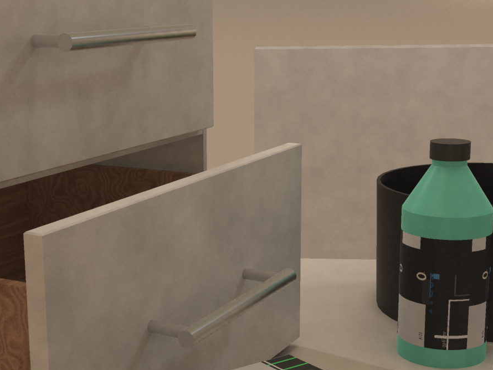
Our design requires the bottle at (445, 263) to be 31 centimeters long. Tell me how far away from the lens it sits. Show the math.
Actual span: about 17.5 cm
Endpoints: (441, 368), (450, 138)
Apparent span = sqrt((450 - 441)^2 + (368 - 138)^2) = 230 px
Focal length: about 980 px
Distance from the camera = focal length * actual span / apparent span = 980 * 17.5 / 230 = 74.6 cm
